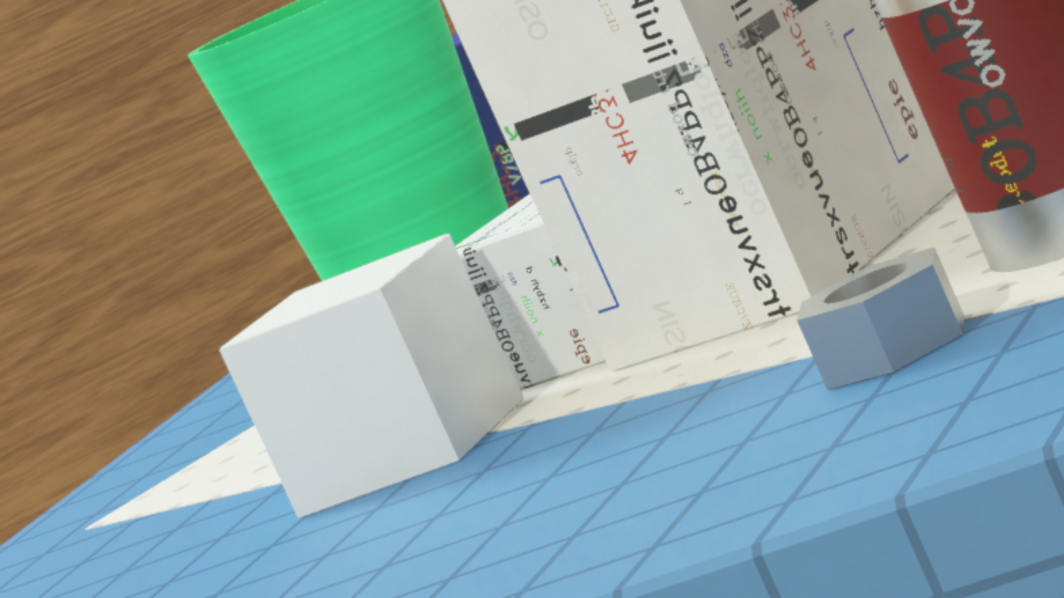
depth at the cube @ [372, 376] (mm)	888
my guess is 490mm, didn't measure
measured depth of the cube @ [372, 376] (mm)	888
